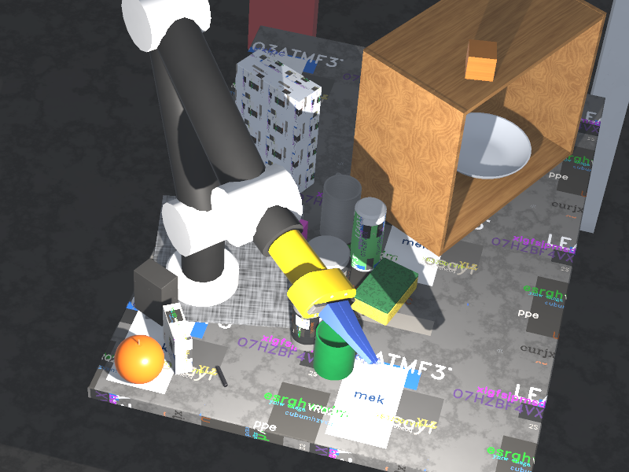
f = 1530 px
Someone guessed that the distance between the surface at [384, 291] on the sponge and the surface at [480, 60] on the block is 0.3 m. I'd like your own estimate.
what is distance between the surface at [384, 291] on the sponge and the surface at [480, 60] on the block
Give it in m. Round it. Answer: 0.4
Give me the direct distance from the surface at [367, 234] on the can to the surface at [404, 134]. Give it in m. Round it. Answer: 0.2
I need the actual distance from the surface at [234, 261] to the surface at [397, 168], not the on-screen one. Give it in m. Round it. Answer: 0.3
